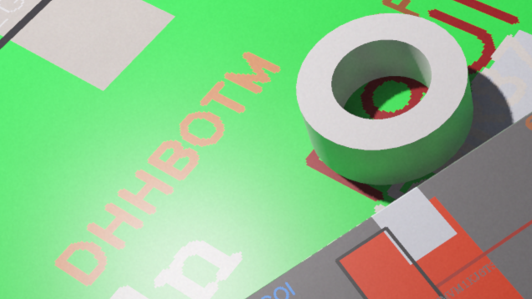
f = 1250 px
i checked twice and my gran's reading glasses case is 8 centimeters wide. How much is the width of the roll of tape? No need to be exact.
roughly 5 centimeters
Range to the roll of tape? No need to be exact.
roughly 38 centimeters
